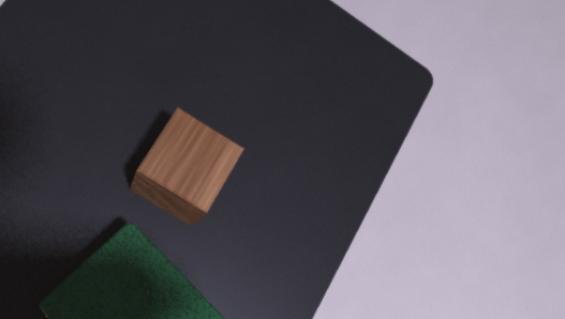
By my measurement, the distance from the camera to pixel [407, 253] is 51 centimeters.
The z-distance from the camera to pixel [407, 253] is 51 centimeters.
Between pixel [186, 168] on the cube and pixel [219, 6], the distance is 17.6 centimeters.
